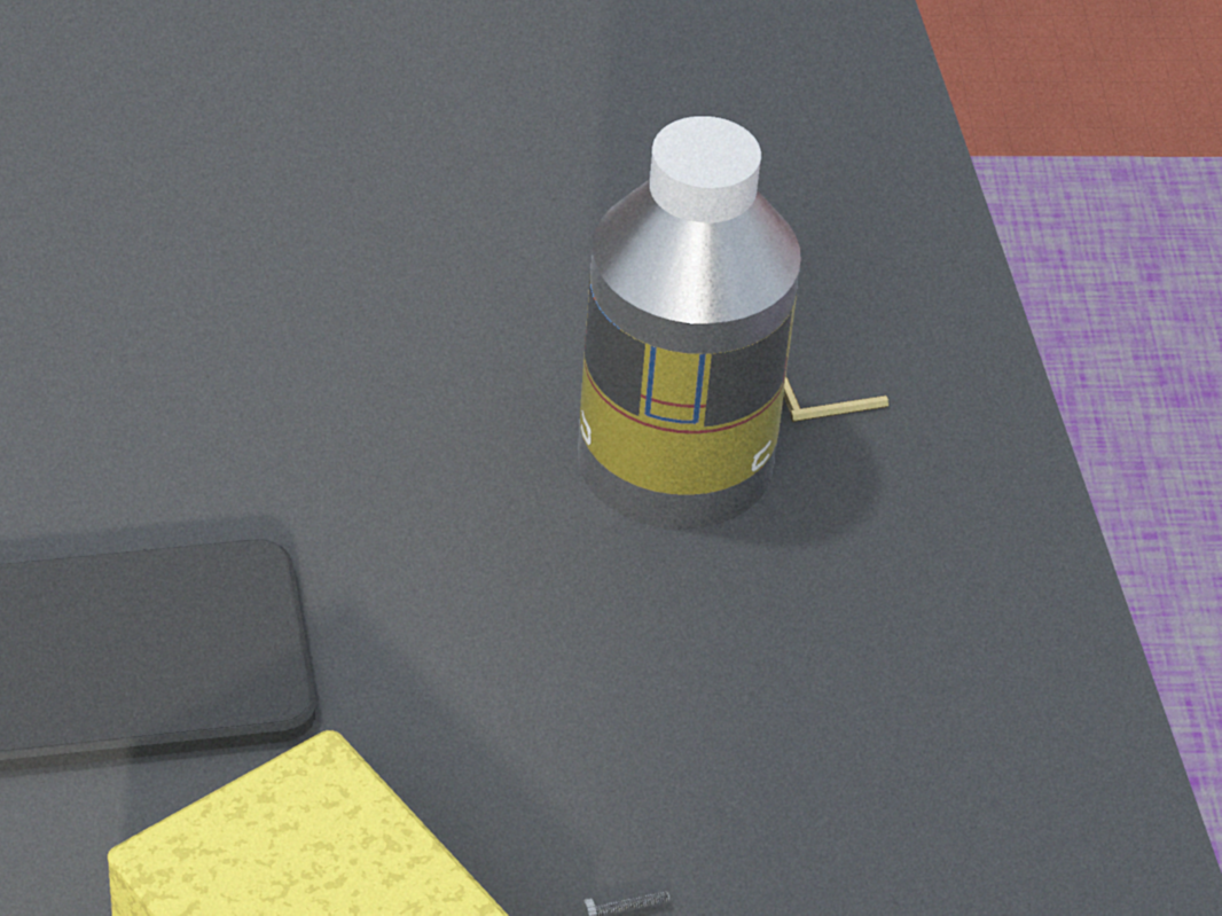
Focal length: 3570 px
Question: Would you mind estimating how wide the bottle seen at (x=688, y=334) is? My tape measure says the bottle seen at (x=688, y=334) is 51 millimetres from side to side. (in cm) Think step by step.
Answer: True span ≈ 5.1 cm, as given
No estimate is needed, so the answer is 5.1 cm.
